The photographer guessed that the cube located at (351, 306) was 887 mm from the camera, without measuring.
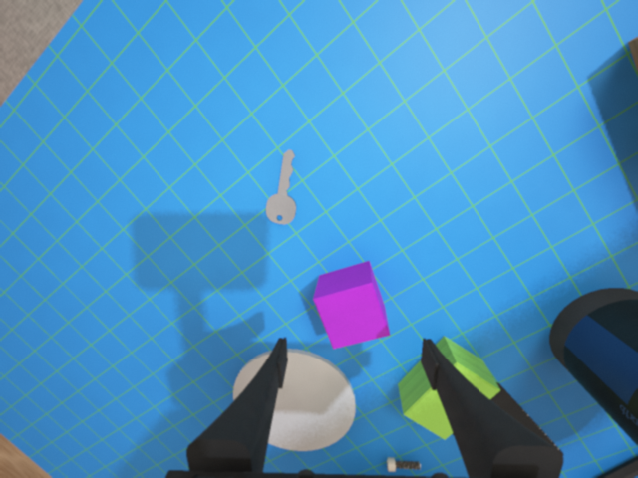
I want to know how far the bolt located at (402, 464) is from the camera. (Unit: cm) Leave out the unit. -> 24.7
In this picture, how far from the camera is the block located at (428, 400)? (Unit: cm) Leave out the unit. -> 19.8
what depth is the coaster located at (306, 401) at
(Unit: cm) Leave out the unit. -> 24.1
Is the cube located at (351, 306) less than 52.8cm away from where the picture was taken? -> yes
